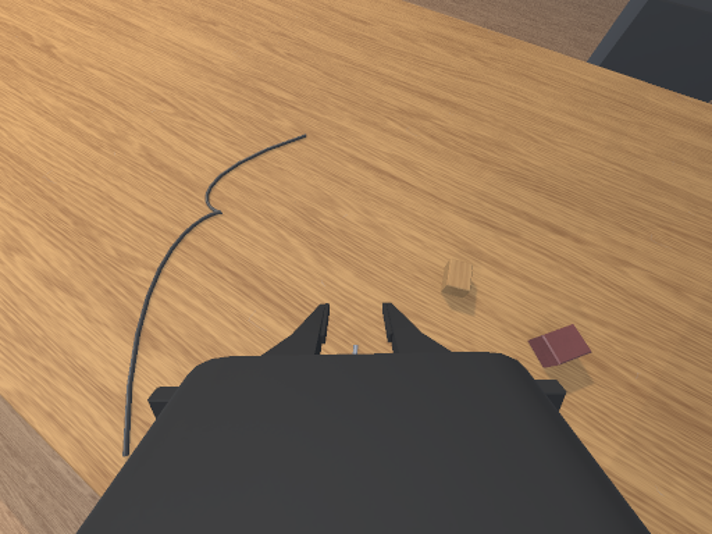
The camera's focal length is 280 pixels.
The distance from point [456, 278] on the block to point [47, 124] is 57.4 cm.
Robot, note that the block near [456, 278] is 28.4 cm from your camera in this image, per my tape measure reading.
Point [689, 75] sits 102 cm from the camera.
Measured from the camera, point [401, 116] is 42.2 cm away.
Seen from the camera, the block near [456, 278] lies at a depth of 28.4 cm.
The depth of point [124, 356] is 26 cm.
